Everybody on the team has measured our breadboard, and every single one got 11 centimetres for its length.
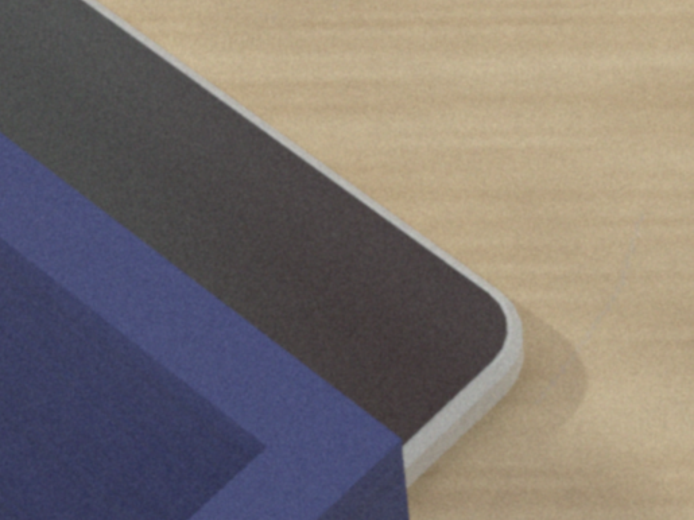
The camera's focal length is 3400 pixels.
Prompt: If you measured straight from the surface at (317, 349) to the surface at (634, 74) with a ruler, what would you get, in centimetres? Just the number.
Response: 7

